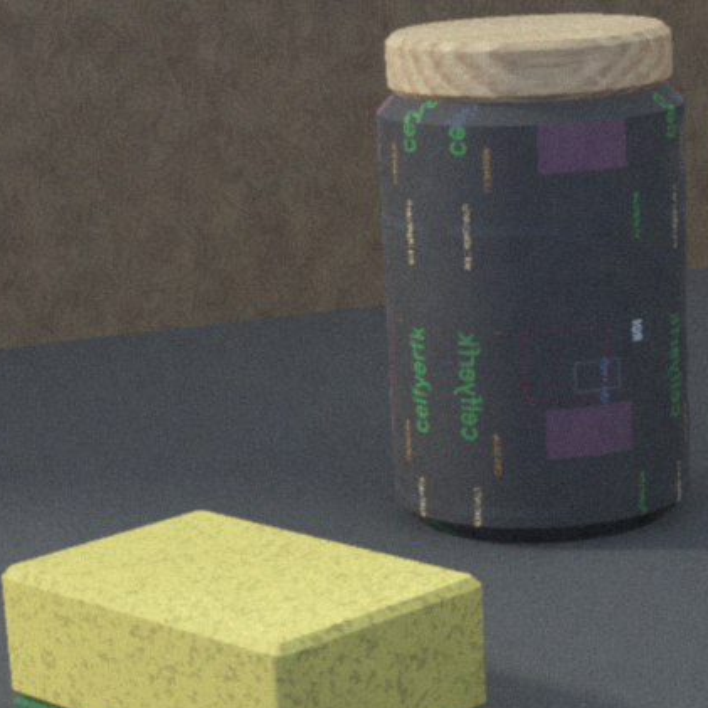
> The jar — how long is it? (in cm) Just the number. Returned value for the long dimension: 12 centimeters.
12
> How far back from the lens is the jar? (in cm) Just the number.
57.7
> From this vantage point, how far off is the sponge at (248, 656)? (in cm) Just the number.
44.6
